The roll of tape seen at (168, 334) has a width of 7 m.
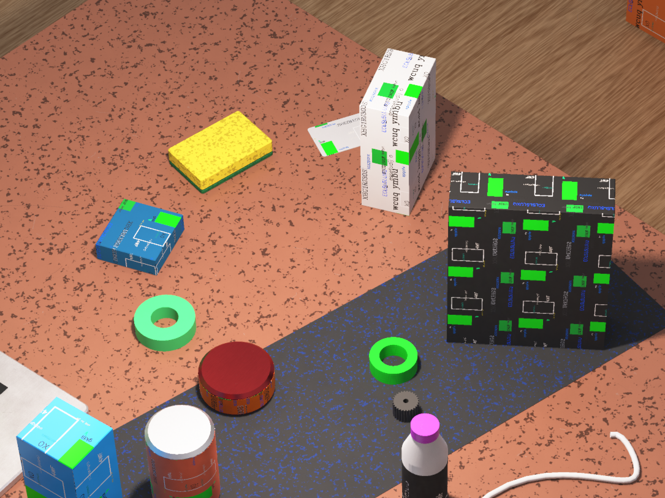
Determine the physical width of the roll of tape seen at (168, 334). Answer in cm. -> 7 m can't be right. It looks like about 7 cm.
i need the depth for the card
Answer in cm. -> approximately 308 cm
